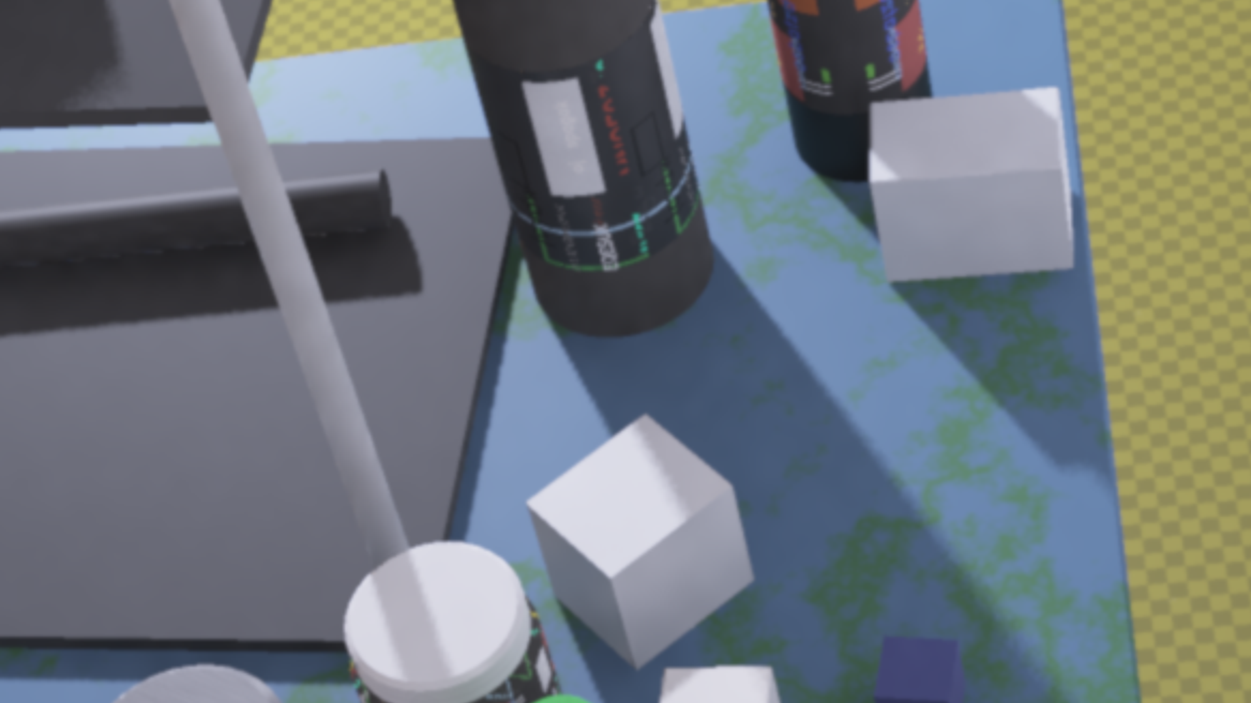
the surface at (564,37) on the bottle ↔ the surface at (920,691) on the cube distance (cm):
26.9
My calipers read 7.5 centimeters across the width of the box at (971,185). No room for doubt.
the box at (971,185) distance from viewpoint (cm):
130.2
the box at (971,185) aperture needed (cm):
7.5
